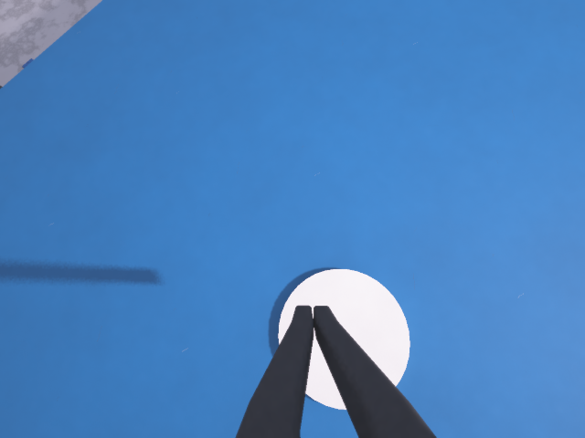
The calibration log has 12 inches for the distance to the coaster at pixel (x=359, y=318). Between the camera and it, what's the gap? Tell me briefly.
The coaster at pixel (x=359, y=318) sits 12 inches from the camera.
